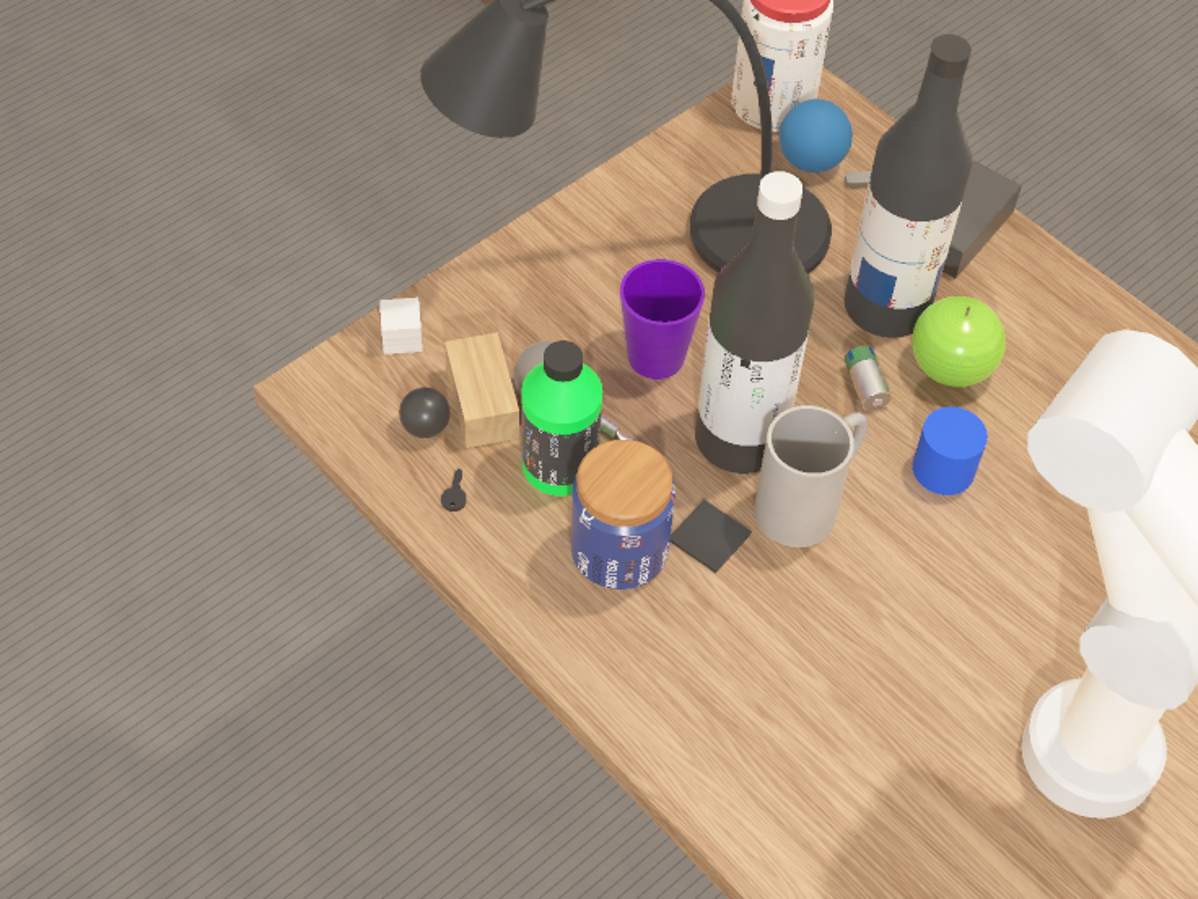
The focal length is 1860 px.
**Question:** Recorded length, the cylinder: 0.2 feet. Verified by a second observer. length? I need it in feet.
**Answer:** 0.2 feet end to end.

